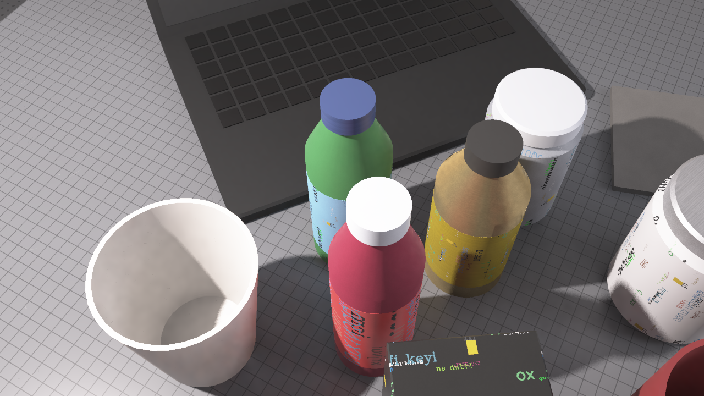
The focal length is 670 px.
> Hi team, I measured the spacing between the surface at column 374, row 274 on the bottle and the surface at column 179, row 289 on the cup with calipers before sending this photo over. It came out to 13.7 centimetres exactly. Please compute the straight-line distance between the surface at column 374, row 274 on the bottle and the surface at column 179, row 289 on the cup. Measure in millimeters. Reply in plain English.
I get 137 mm.
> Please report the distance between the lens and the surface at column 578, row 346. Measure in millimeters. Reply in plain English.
The camera is 349 mm from the surface at column 578, row 346.
